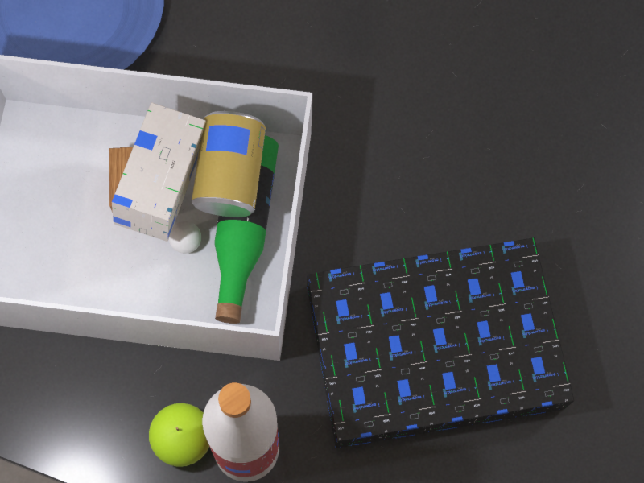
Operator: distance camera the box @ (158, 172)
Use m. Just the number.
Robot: 1.34
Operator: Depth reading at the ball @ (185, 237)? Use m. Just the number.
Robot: 1.421
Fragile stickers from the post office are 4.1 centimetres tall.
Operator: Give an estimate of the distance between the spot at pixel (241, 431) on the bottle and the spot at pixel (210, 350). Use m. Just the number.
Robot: 0.264
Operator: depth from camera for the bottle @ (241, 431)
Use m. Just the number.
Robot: 1.159
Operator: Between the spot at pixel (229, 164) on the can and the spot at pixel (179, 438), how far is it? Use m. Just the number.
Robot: 0.314
